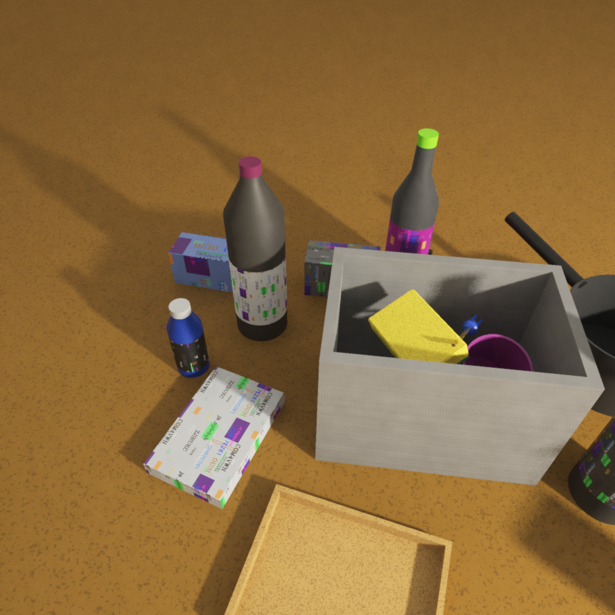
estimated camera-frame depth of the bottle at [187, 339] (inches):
29
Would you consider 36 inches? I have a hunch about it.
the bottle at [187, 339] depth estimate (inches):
29
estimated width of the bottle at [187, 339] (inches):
2
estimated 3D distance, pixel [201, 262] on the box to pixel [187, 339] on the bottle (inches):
8
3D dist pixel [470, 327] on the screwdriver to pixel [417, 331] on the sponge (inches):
3
